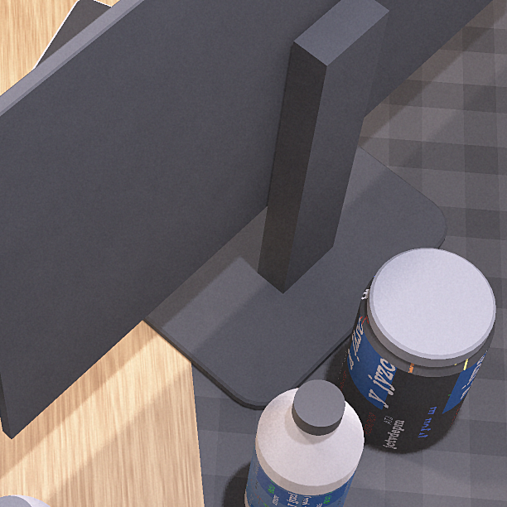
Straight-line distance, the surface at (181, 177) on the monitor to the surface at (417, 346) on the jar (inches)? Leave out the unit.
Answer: 7.2
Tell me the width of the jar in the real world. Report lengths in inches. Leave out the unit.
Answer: 3.2
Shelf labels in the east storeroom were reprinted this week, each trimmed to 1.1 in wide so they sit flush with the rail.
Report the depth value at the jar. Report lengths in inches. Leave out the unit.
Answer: 36
